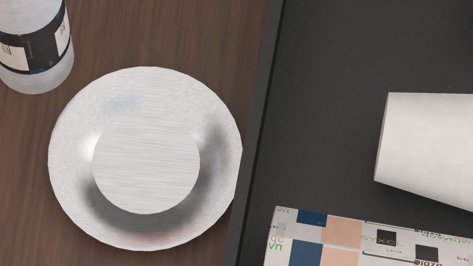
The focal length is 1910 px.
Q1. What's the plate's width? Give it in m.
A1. 0.14 meters.

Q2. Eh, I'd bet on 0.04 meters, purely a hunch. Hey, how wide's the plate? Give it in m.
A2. 0.14 meters.

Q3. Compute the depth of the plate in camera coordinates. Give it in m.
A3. 1.4 meters.

